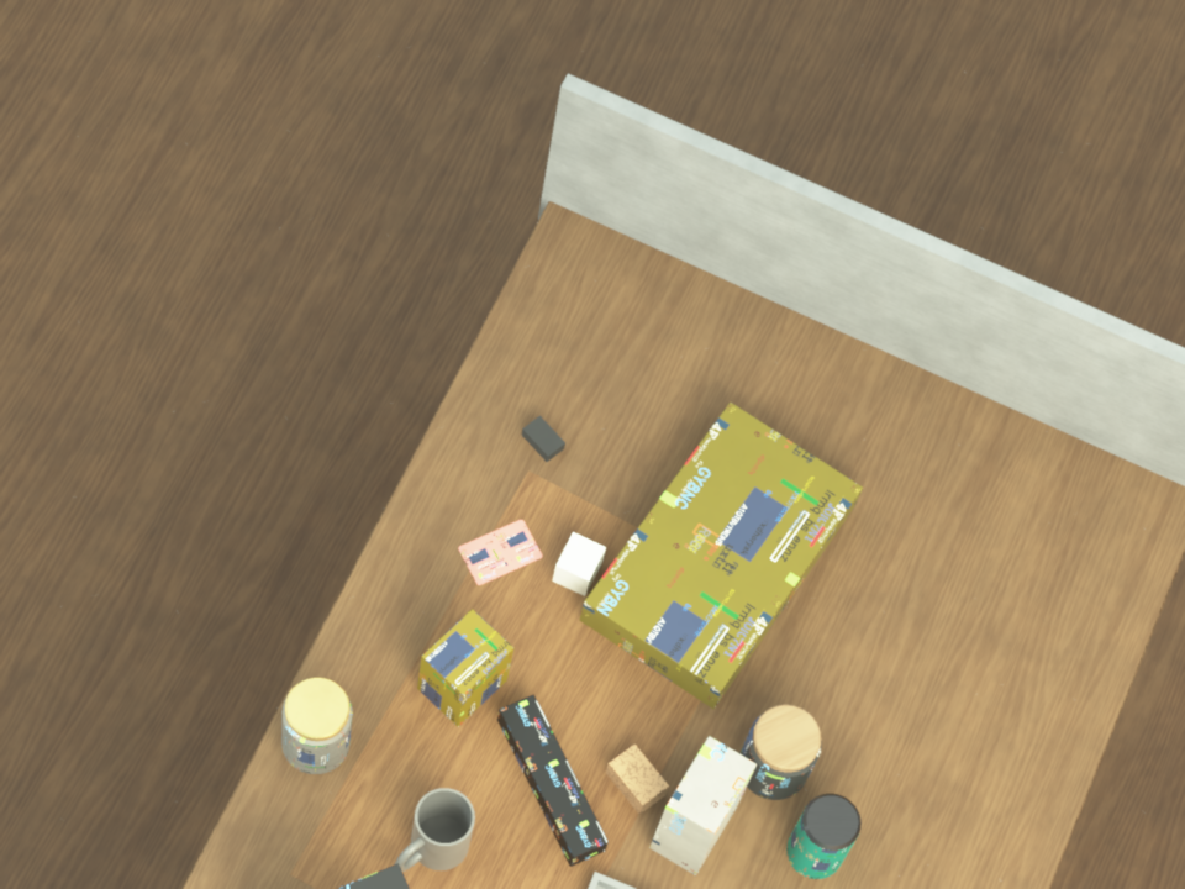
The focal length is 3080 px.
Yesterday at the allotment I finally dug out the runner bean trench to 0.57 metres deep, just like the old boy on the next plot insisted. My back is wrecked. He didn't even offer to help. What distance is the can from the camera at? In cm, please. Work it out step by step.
Actual size ≈ 6.5 cm
Endpoints: (797, 822), (849, 850)
Size in the image = √((849 − 797)² + (850 − 822)²) = 59 px
Distance = focal length × actual size / size in the image = 3080 × 6.5 / 59 = 339.3 cm
